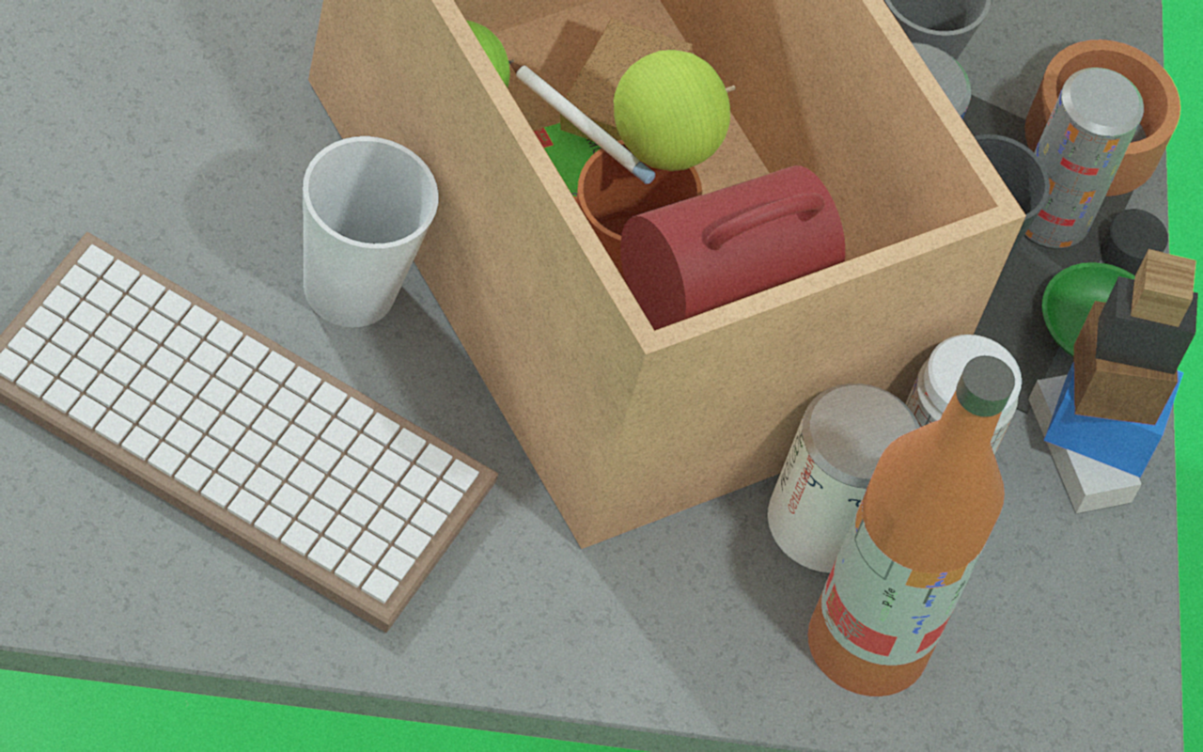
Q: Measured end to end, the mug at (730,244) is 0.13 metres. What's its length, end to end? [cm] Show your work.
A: Real size = 13.0 cm (given)
There's nothing to calculate: the length is 13.0 cm.
